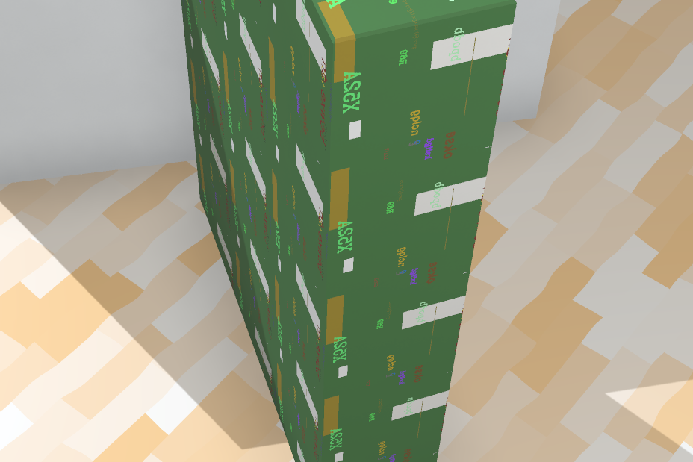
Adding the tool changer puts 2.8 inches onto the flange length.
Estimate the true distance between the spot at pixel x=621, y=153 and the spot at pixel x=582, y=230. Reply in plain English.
Approximately 2.4 inches.
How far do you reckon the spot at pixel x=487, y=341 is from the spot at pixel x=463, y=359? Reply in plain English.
About 0.6 inches apart.
